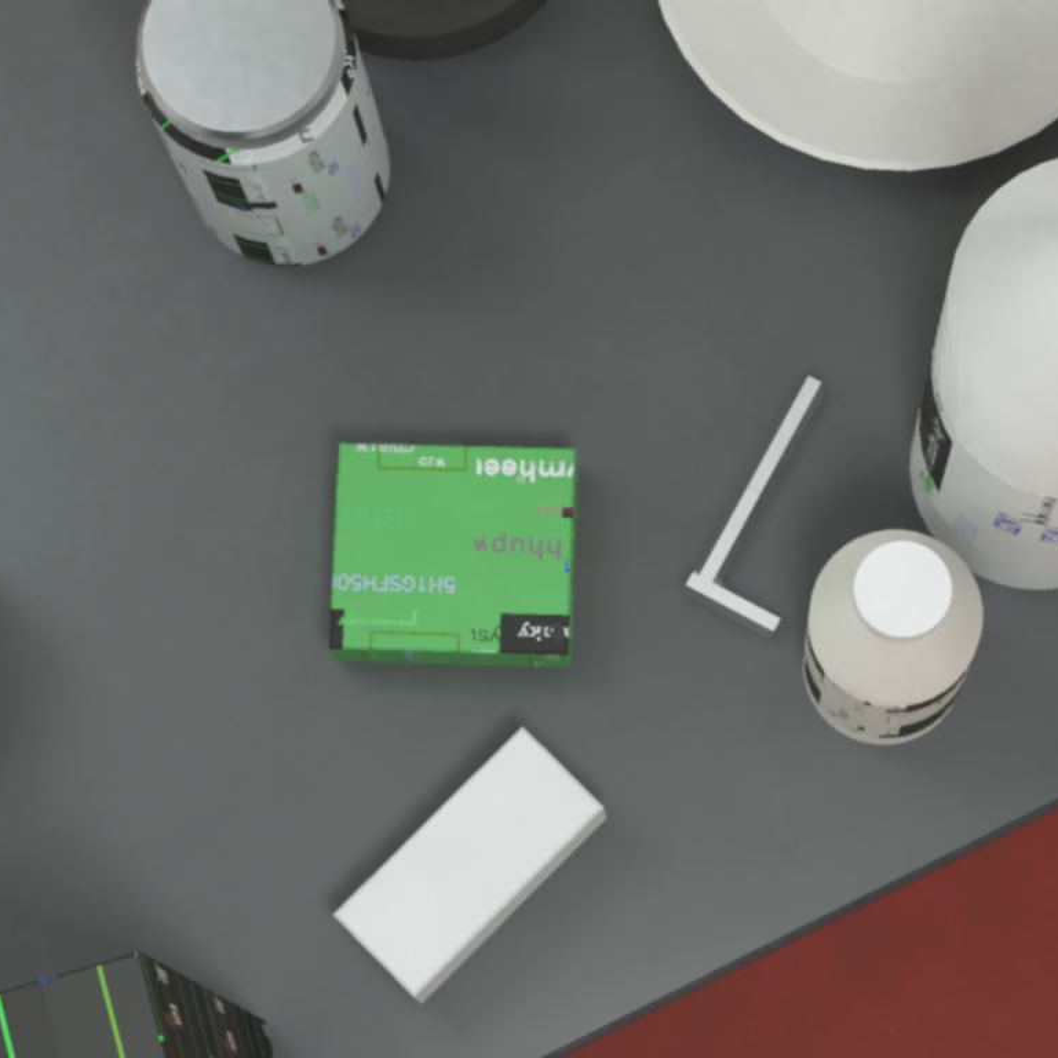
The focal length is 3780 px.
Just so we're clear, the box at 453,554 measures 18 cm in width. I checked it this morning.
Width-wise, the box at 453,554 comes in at 18 cm.
